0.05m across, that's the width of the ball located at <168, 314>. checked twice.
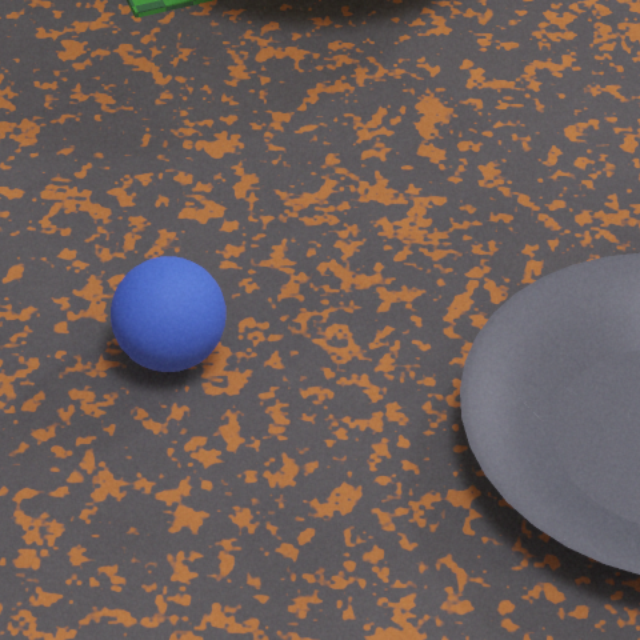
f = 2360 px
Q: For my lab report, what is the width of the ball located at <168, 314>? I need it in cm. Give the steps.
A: Physical size = 5.0 cm (your figure)
There's nothing to calculate: the width is 5.0 cm.
